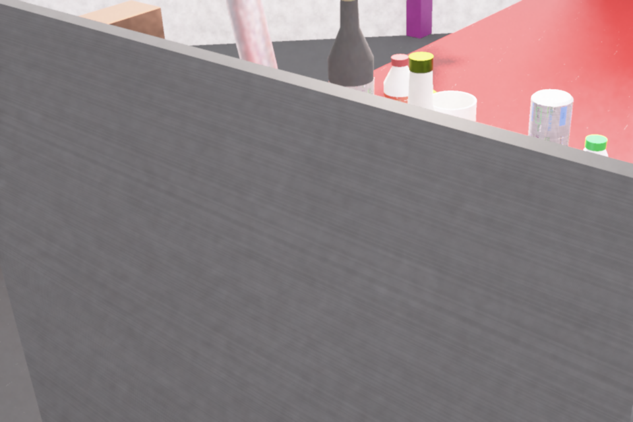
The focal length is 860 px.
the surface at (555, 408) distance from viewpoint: 67.6 cm
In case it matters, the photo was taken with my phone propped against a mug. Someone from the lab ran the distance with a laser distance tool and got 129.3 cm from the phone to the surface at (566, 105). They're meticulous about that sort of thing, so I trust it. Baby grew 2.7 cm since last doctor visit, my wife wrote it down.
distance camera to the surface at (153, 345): 102.3 cm
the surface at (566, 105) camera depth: 129.3 cm
